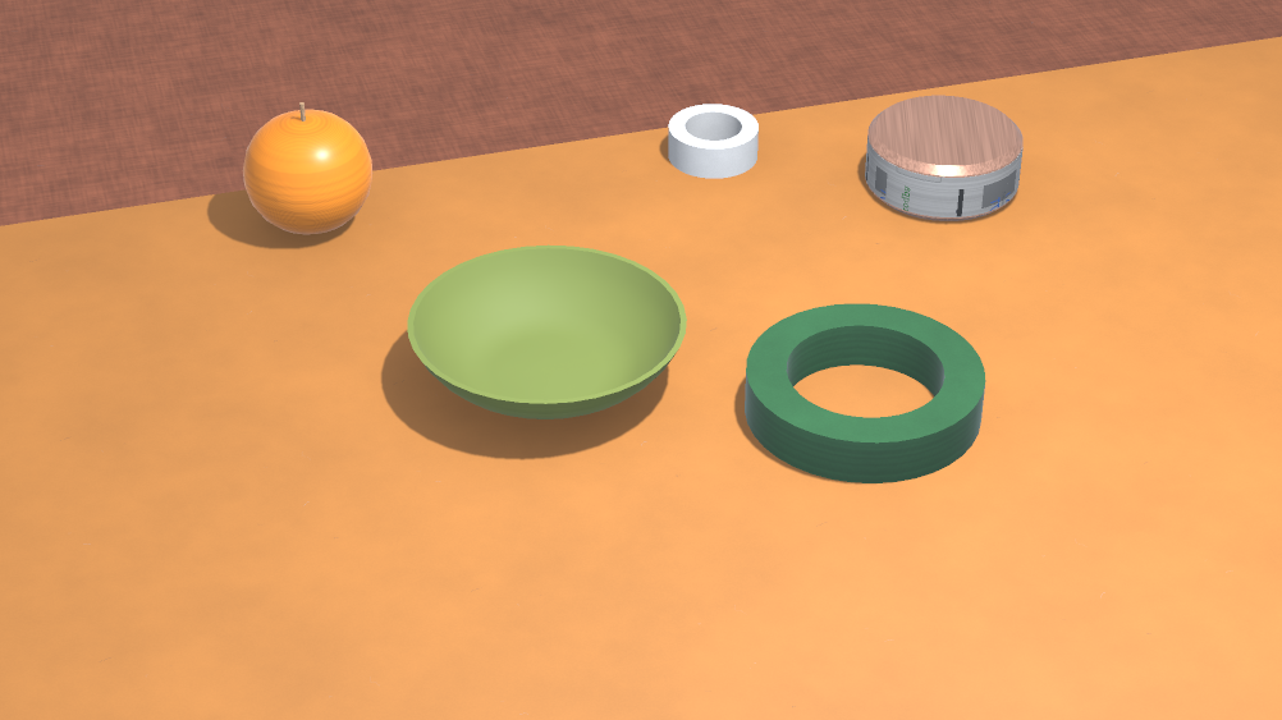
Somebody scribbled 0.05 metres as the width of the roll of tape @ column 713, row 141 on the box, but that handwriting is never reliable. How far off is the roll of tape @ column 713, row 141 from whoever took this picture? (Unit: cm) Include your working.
Physical size ≈ 5.0 cm
Opposite edges: (668, 141), (758, 141)
Apparent size = 758 - 668 = 90 px
Focal length ≈ 2430 px
Depth = focal length · physical size / apparent size = 2430 · 5.0 / 90 = 135.0 cm
